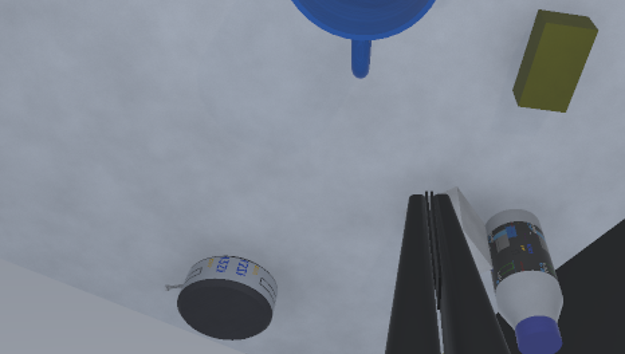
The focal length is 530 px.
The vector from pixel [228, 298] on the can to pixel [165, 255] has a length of 2.9 inches.
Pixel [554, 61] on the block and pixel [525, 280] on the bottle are 6.2 inches apart.
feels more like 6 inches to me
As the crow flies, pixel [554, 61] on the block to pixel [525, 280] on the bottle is 6.2 inches.
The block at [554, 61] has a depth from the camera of 12.4 inches.
